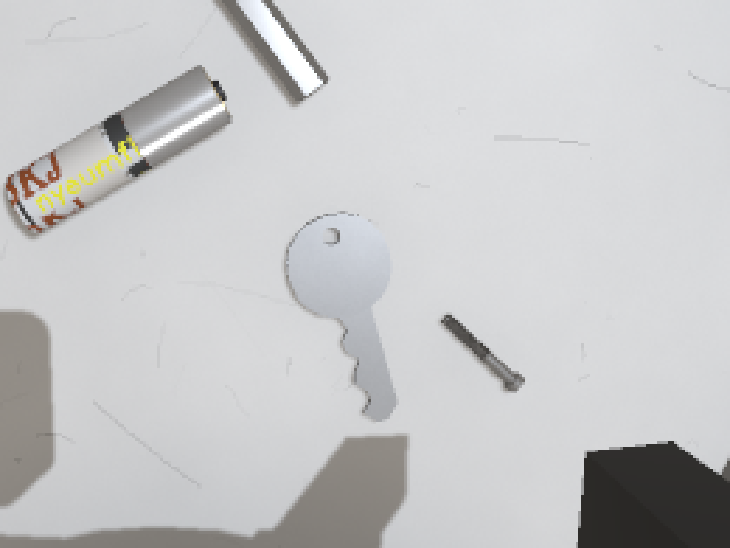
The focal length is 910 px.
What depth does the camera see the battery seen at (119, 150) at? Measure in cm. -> 18.3 centimeters
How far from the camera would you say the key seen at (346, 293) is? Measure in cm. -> 20.5 centimeters
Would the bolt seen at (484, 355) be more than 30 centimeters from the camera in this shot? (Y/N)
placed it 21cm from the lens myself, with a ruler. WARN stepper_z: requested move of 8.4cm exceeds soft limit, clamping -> N
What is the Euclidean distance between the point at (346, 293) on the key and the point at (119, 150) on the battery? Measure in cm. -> 5.9 centimeters
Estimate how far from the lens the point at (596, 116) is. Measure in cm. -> 20.8 centimeters
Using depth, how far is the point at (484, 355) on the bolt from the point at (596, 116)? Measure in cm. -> 6.1 centimeters
